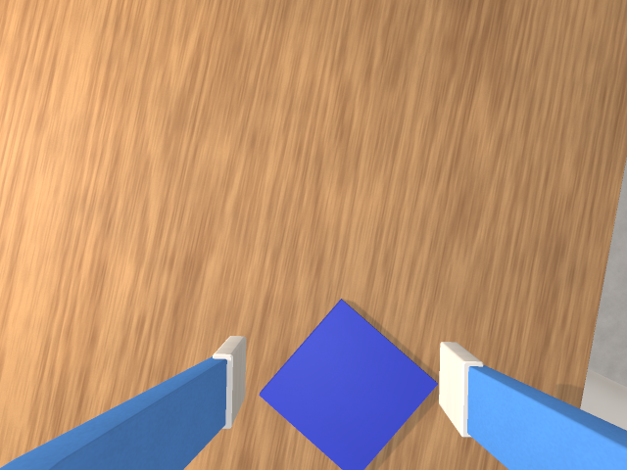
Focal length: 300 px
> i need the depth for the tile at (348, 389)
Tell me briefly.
20 centimeters or so.
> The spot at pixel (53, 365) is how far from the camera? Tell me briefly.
20.8 centimeters from the camera.
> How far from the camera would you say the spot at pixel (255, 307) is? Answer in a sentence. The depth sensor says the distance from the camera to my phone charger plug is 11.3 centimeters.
That's 20.7 centimeters.
